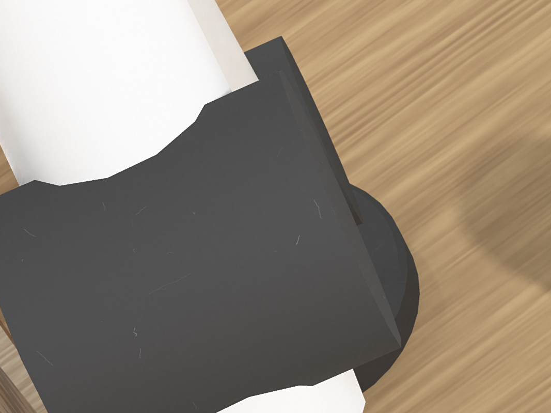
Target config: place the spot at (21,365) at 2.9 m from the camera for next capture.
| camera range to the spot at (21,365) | 2.573 m |
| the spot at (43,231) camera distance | 0.94 m |
